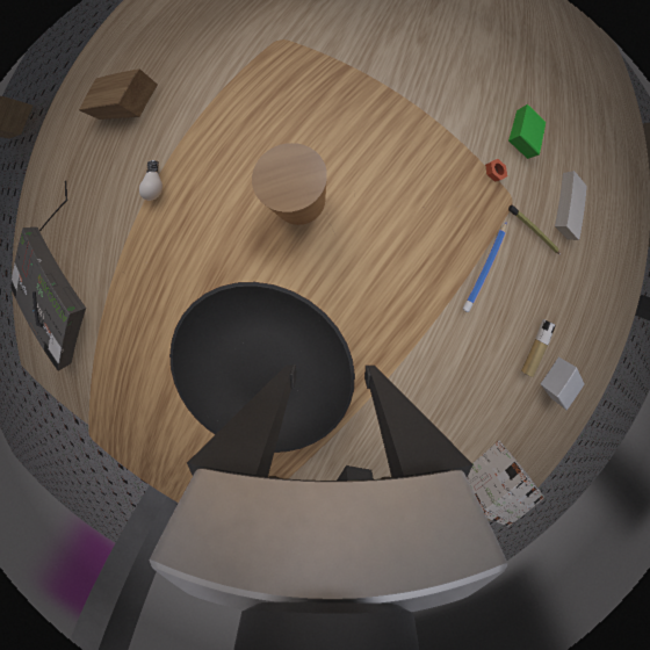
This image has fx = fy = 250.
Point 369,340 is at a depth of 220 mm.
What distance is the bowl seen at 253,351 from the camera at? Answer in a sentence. The depth is 217 mm.
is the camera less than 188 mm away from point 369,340 no
